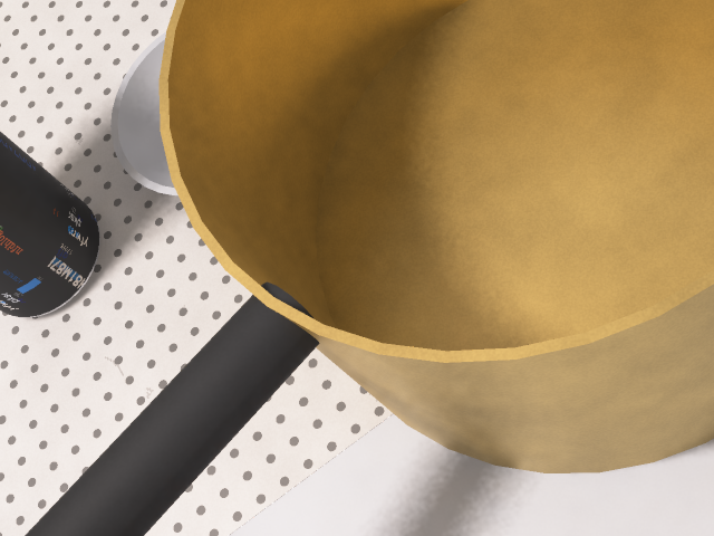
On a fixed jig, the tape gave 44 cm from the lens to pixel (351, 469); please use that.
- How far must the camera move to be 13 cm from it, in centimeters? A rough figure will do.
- 31 cm.
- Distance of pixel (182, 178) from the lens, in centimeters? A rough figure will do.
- 37 cm.
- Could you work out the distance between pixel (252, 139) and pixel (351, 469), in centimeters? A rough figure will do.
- 12 cm.
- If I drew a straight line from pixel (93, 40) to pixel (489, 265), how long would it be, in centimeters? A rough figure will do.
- 21 cm.
